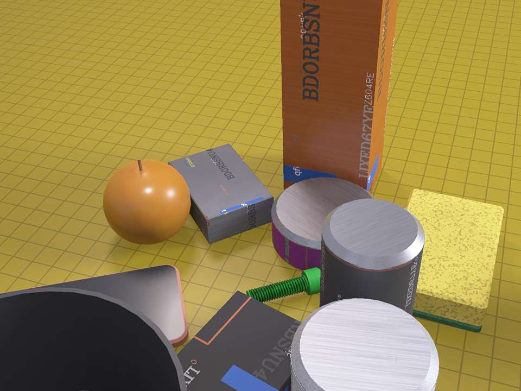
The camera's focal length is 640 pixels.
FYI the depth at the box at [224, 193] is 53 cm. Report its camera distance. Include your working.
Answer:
Distance ~ 53.0 cm (from the question)
So the depth is 53.0 cm.
